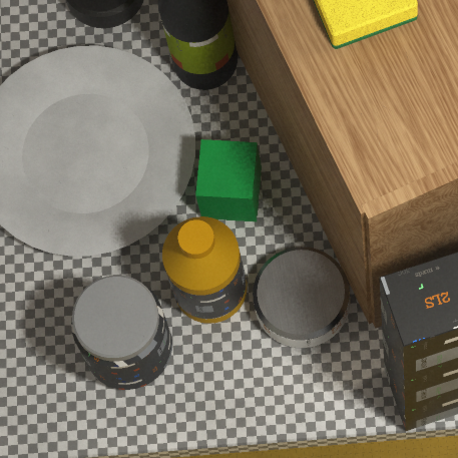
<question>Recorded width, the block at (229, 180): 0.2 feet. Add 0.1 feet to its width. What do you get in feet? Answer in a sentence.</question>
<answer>Going by the figure you gave, it's 0.3 feet.</answer>
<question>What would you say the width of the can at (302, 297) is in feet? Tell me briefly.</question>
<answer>0.3 feet</answer>
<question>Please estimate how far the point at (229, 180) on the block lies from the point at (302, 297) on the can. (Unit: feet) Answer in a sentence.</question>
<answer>I get 0.4 feet.</answer>
